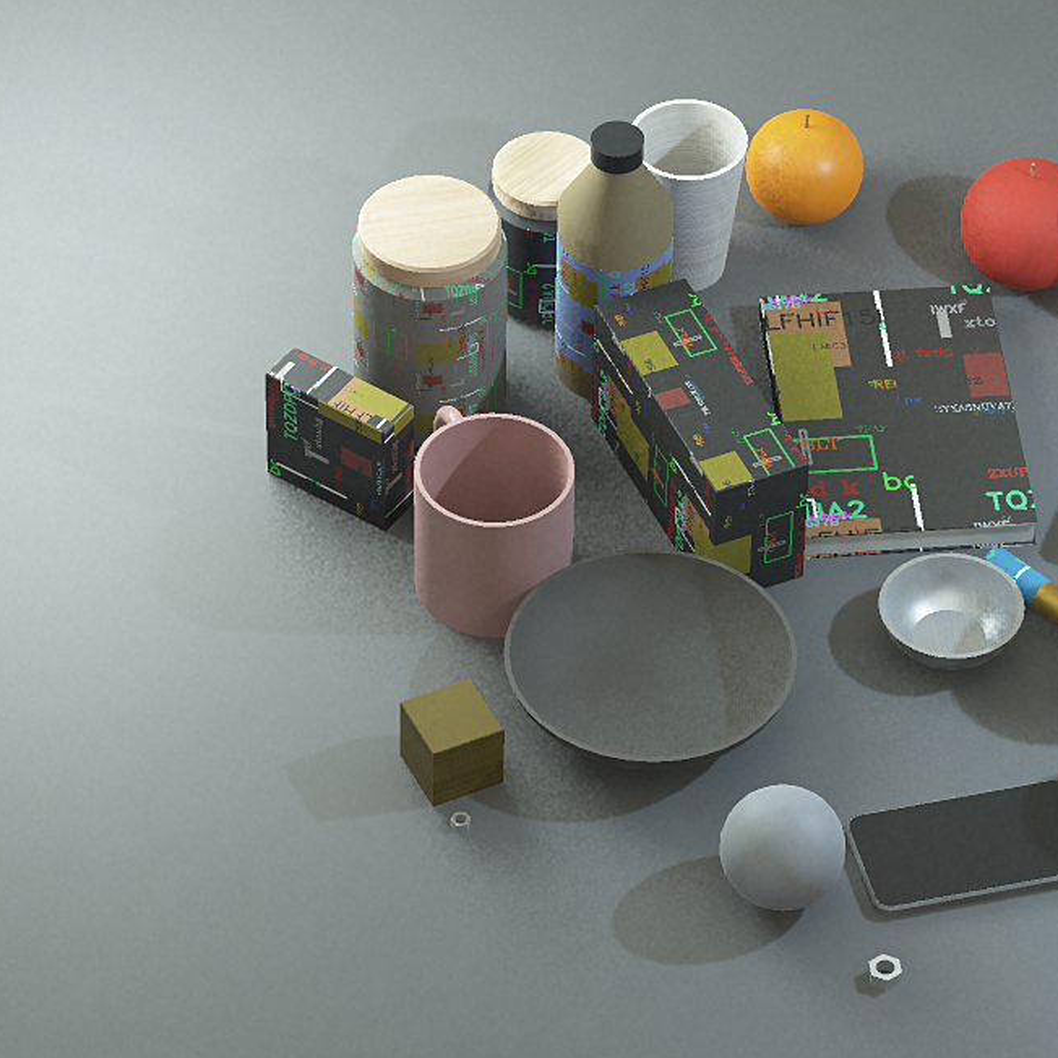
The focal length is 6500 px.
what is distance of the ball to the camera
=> 3.4 metres.
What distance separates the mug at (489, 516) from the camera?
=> 3.64 metres.
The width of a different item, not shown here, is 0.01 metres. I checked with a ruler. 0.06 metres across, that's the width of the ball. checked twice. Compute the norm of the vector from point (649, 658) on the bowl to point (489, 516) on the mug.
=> 0.13 metres.
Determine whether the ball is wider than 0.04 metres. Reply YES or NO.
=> YES.
